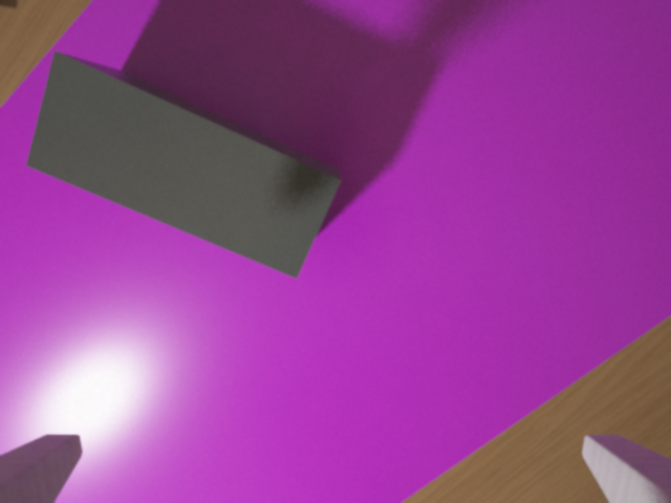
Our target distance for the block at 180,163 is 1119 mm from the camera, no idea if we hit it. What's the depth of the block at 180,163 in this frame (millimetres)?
121
